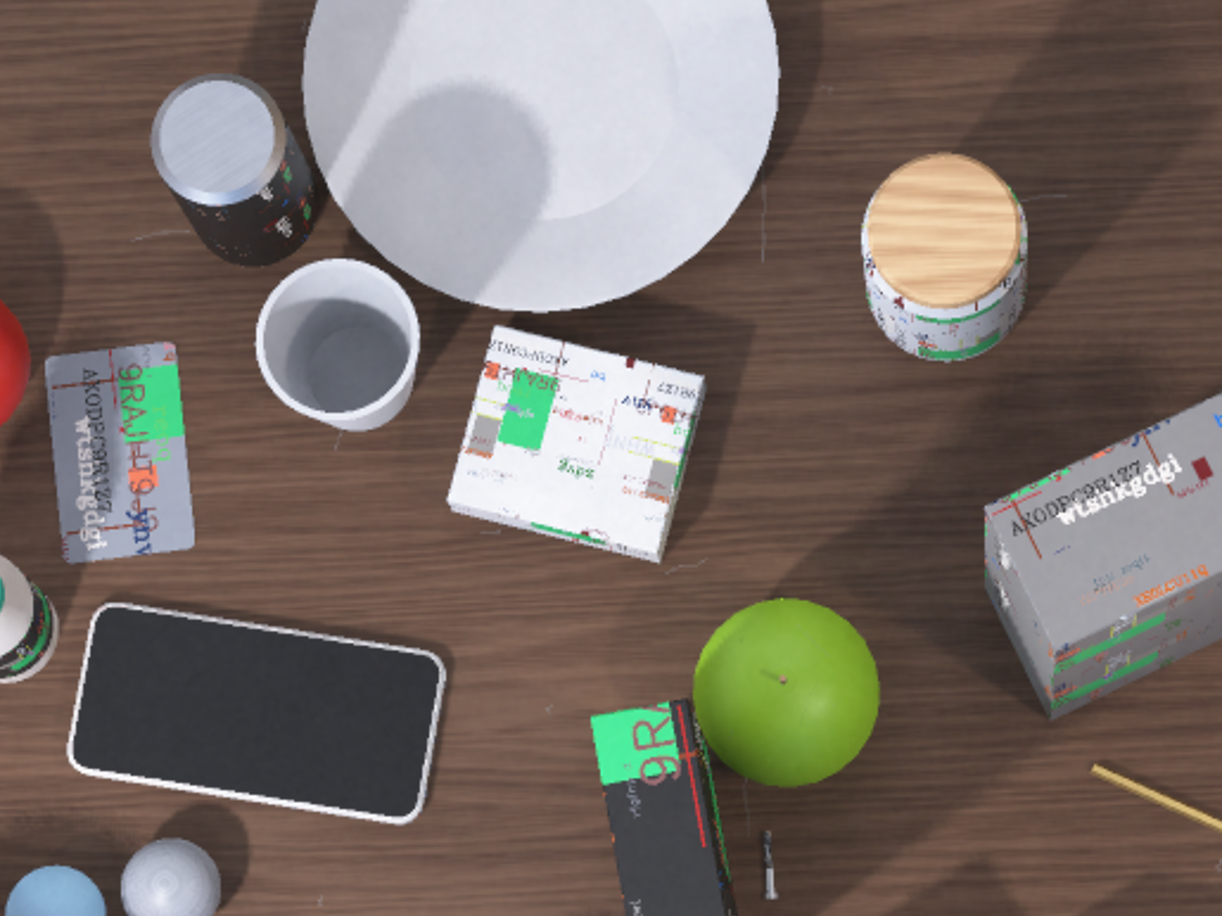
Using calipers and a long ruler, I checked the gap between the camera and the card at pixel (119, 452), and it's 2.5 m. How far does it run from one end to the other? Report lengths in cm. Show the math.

Depth = 250.0 cm, as given
Endpoints: (109, 350), (129, 553)
Size in the image = √((129 - 109)² + (553 - 350)²) = 204 px
Focal length ≈ 6300 px
Physical size = depth × size in the image / focal length = 250.0 × 204 / 6300 = 8.1 cm
